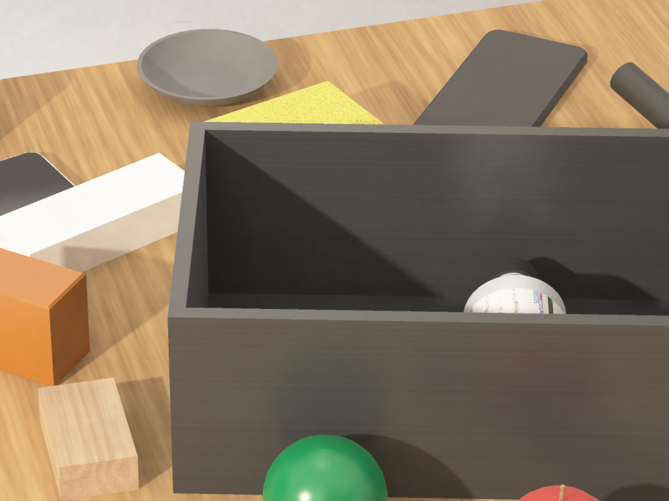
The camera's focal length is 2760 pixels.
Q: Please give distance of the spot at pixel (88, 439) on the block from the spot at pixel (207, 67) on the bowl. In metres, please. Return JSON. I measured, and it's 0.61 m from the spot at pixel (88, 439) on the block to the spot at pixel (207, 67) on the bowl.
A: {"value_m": 0.61}
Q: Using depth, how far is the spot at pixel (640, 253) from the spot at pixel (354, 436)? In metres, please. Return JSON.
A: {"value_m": 0.35}
